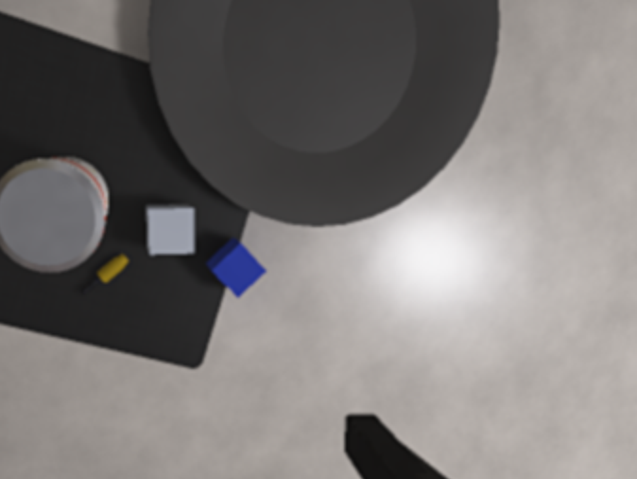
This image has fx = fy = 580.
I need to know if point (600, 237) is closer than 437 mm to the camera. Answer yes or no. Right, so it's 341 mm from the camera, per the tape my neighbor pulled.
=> Yes
